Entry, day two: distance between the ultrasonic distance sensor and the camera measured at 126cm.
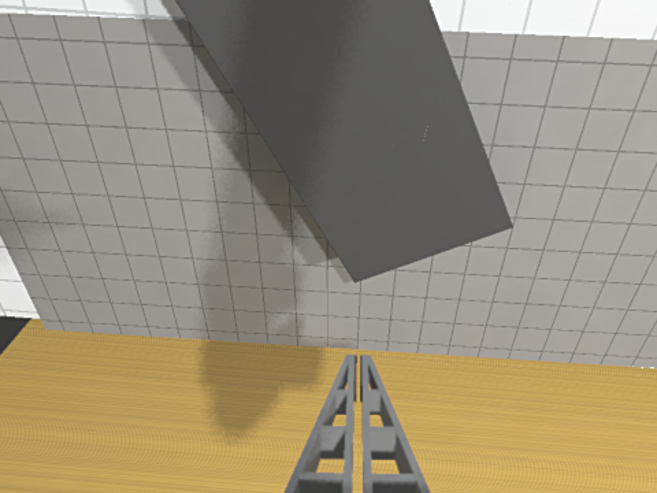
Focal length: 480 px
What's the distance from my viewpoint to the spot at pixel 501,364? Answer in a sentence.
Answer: The z-distance from the camera to the spot at pixel 501,364 is 78cm.
